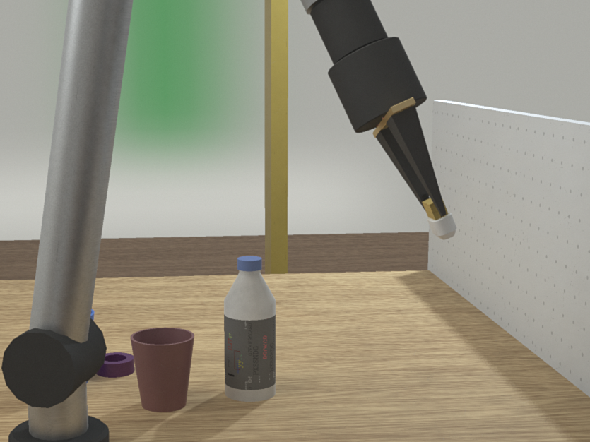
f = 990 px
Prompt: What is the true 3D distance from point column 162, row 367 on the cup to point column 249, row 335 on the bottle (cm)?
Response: About 11.4 cm.

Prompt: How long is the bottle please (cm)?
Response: About 17.8 cm.

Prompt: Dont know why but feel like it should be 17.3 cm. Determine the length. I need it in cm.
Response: About 17.8 cm.

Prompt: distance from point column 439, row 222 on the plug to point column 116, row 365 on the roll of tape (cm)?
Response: About 56.8 cm.

